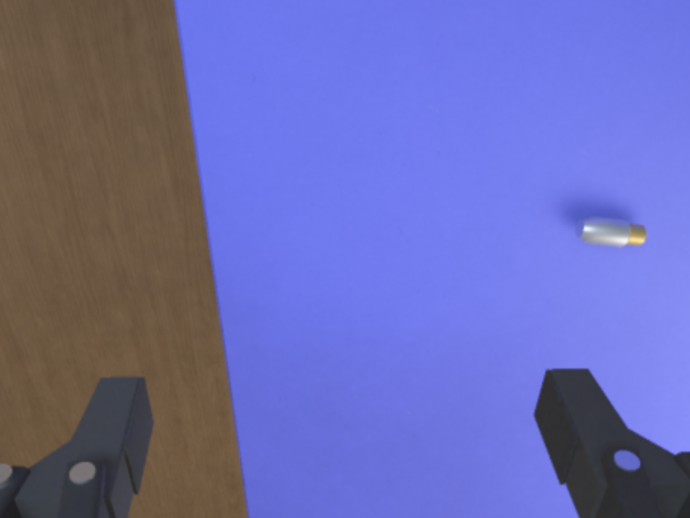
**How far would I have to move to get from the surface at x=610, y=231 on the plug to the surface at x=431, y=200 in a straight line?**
About 115mm.

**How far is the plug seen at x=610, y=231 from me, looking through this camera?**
It's roughly 441mm from the lens.

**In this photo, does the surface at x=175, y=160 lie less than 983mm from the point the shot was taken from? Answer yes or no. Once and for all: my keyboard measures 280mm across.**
No.

